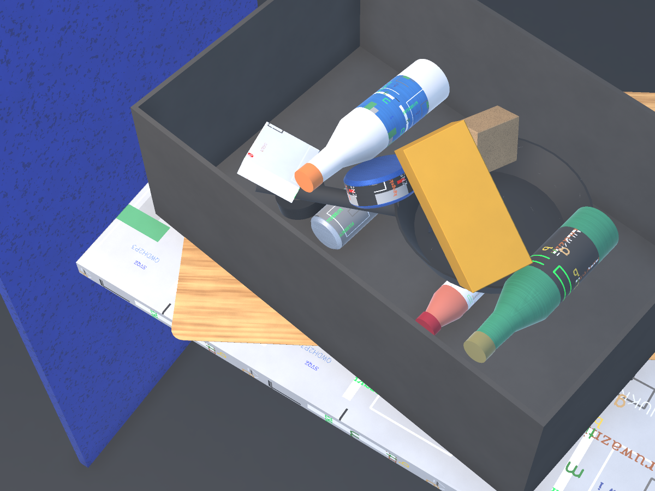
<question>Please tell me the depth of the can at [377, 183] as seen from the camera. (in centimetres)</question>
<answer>141 cm</answer>
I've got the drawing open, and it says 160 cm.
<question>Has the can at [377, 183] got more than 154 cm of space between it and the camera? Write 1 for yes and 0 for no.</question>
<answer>1</answer>
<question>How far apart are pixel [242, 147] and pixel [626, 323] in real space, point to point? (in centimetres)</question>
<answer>63 cm</answer>
